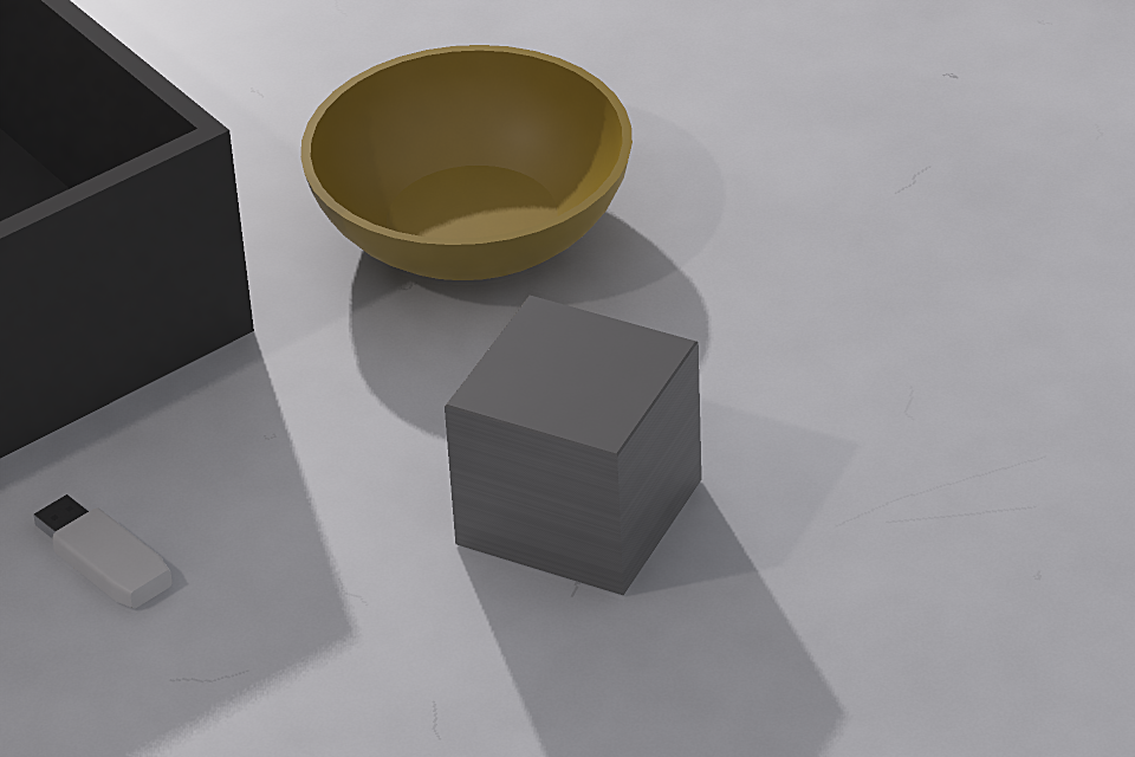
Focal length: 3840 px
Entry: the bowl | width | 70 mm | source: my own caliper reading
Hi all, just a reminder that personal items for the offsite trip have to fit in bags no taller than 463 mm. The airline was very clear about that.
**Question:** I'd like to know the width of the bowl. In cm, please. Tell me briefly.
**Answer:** 7cm wide.

